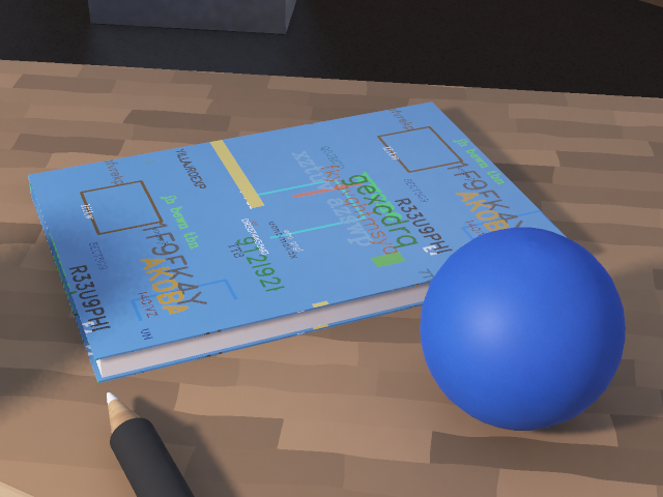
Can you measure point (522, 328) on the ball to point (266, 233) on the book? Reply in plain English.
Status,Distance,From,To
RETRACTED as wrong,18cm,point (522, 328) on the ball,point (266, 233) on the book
Taking depth into account, point (522, 328) on the ball and point (266, 233) on the book are 15.7cm apart.

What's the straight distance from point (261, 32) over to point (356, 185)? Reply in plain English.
A straight line from point (261, 32) to point (356, 185) would be 241.6cm long.

